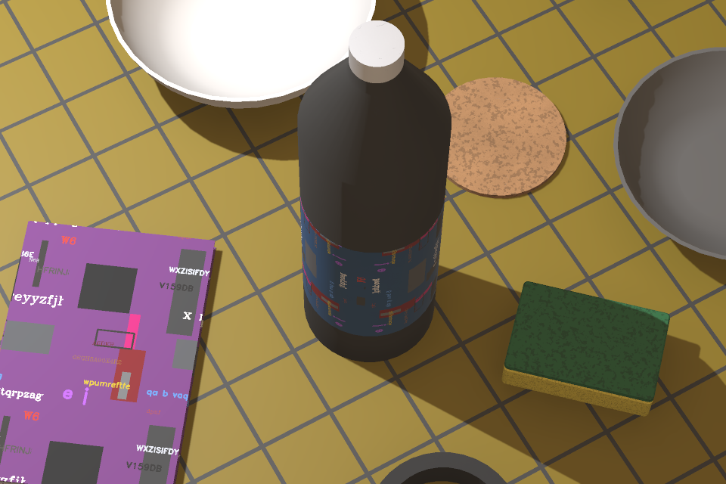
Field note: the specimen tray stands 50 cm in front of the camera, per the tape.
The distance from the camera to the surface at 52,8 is 143.1 cm.
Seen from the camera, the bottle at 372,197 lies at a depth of 110.5 cm.
